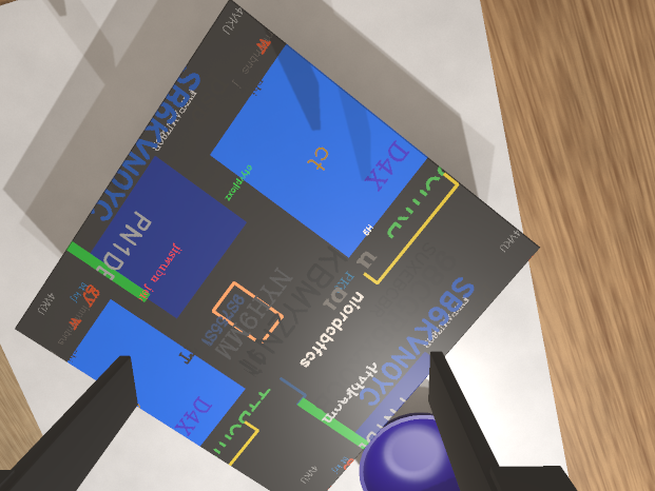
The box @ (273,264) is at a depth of 224 mm.
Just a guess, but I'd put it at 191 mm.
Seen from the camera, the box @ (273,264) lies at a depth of 224 mm.
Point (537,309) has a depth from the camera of 316 mm.
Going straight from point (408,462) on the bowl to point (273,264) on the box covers 213 mm.
